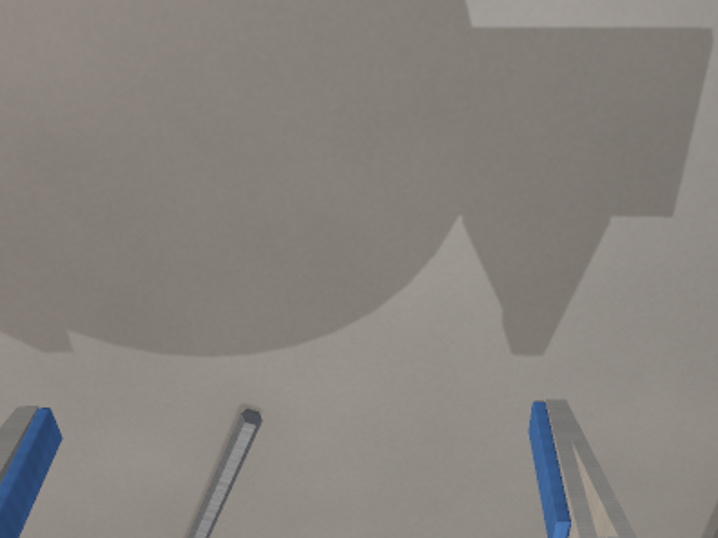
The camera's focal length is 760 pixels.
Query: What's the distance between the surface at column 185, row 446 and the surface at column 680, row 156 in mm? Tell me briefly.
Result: Around 92 millimeters, point to point.
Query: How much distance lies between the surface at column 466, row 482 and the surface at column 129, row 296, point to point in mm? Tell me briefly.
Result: Roughly 66 millimeters.
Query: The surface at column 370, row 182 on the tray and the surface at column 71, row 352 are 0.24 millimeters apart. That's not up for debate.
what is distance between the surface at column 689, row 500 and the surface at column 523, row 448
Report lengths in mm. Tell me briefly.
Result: About 34 millimeters, straight-line.
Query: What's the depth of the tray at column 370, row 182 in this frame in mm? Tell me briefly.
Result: Roughly 99 millimeters.
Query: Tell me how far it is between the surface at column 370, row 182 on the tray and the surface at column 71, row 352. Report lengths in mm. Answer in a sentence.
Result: Roughly 56 millimeters. The 0.24 millimeters figure must have the wrong number or unit.
